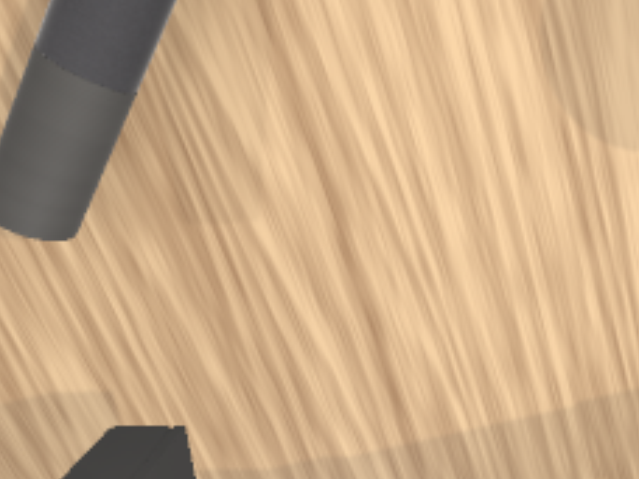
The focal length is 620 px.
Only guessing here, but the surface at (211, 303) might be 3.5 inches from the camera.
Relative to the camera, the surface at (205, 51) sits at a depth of 4.4 inches.
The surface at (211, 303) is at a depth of 4.9 inches.
